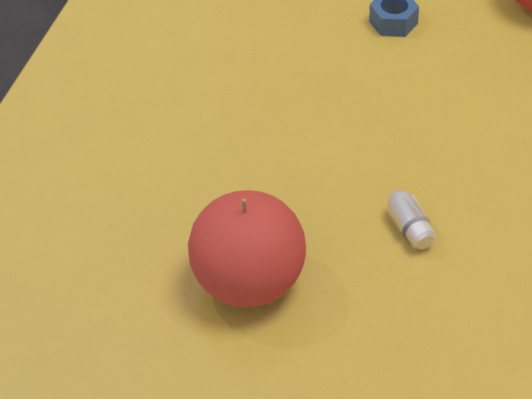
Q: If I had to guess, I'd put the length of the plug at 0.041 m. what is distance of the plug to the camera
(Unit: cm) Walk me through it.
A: True size ≈ 4.2 cm
Edge pixels: (393, 193), (428, 247)
Apparent size = √((428 - 393)² + (247 - 193)²) = 64 px
Focal length ≈ 1280 px
Distance from the camera = focal length · true size / apparent size = 1280 · 4.2 / 64 = 84.0 cm
